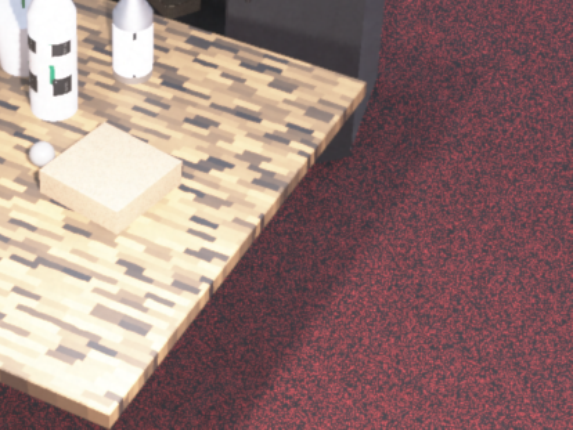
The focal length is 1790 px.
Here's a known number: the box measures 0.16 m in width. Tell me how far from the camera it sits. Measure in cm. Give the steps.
Real size ≈ 16.0 cm (from the question)
Edges: (66, 152), (157, 202)
Size in the image = sqrt((157 - 66)^2 + (202 - 152)^2) = 104 px
Distance from the camera = focal length * real size / size in the image = 1790 * 16.0 / 104 = 275.4 cm
